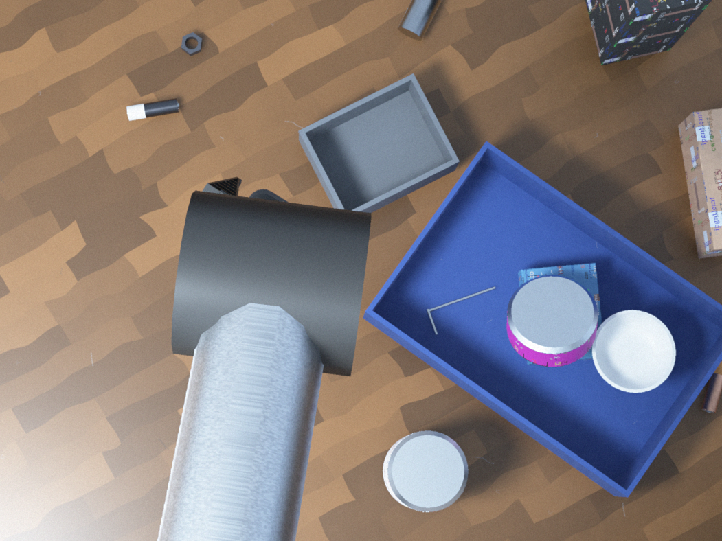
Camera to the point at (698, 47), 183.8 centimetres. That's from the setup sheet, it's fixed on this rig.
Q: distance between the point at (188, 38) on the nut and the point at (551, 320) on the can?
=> 45.8 centimetres
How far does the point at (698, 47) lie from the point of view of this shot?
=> 183.8 centimetres
